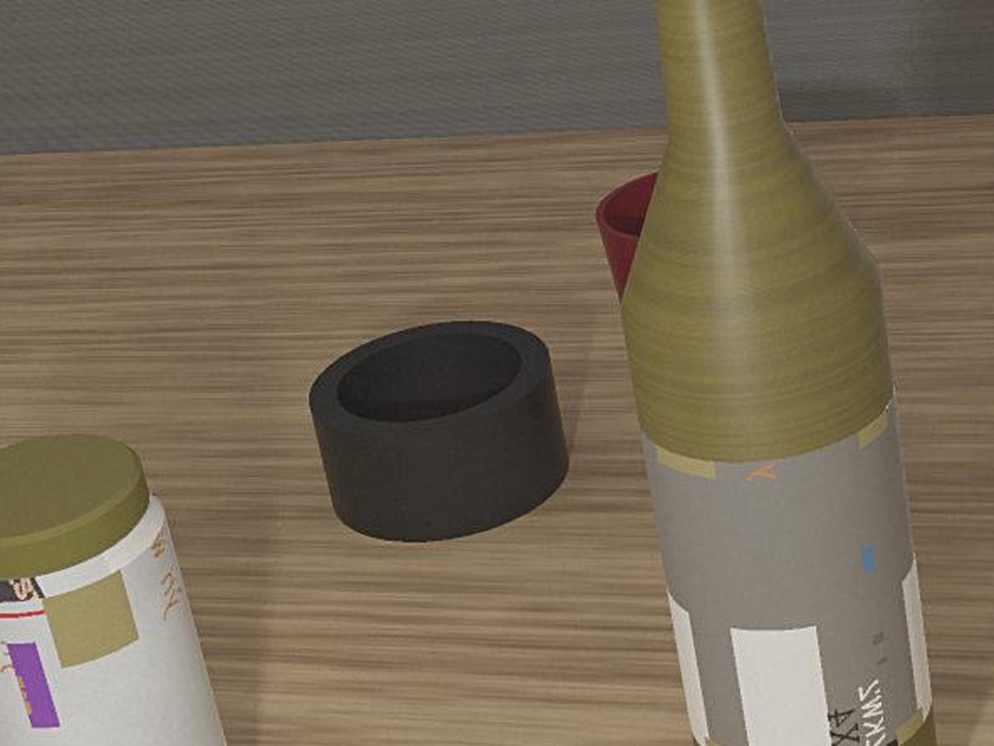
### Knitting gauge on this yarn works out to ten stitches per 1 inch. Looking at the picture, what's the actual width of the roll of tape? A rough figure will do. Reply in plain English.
It measures about 4 inches.

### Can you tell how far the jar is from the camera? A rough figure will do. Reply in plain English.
Close to 34 inches.

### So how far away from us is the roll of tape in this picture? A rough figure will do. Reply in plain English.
43 inches or so.

